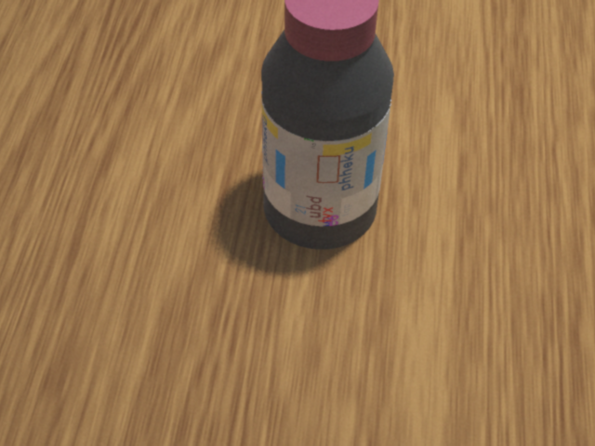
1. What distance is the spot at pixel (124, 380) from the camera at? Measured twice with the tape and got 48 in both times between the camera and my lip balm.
13 in
